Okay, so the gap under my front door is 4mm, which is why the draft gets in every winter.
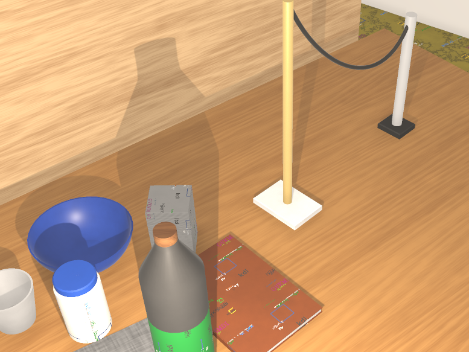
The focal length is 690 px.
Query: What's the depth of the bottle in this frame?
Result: roughly 919mm
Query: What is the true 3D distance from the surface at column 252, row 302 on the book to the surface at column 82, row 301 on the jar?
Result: roughly 280mm
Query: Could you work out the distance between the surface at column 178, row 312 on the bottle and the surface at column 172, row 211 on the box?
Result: roughly 294mm
